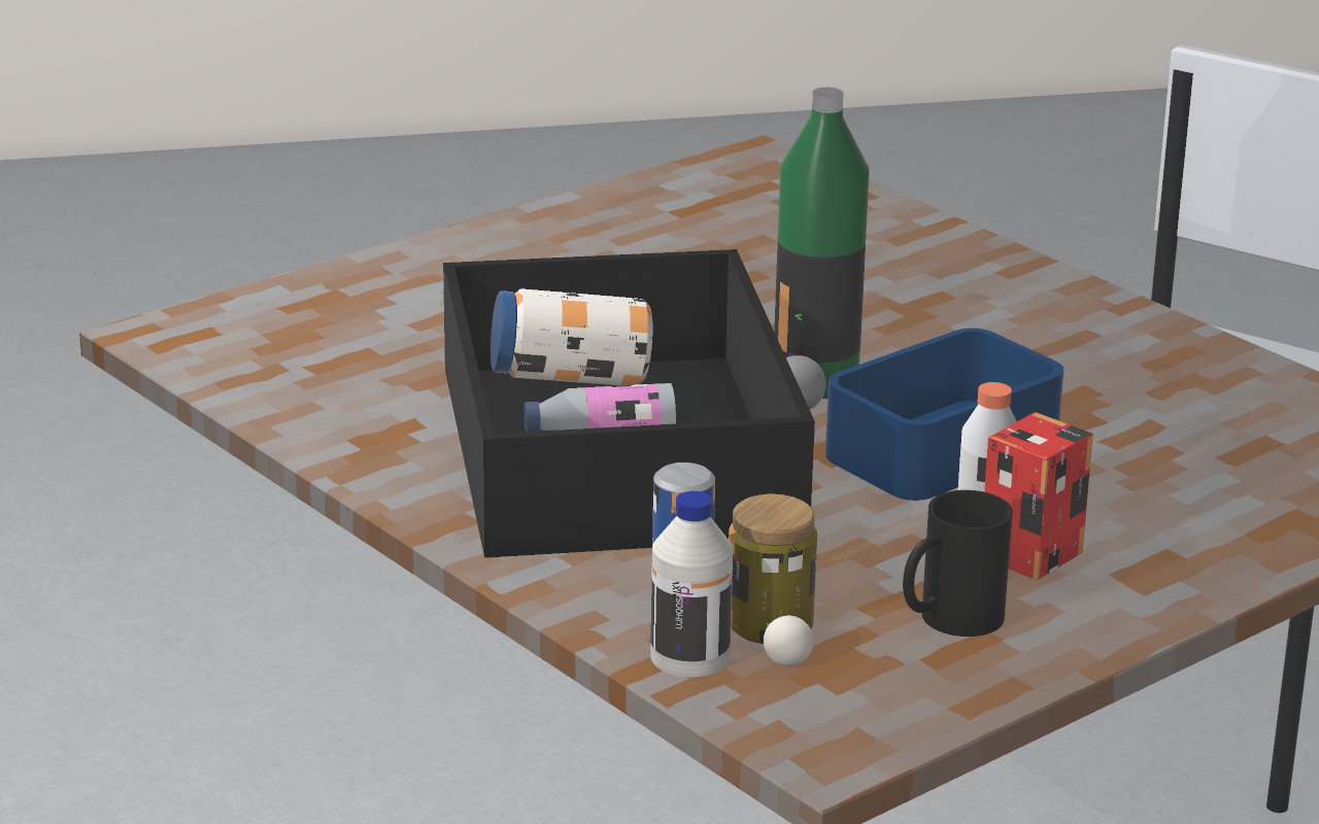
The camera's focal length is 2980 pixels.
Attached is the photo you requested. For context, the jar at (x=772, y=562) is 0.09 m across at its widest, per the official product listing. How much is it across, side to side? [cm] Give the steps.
True span = 9.0 cm (as stated)
Answer: 9.0 cm
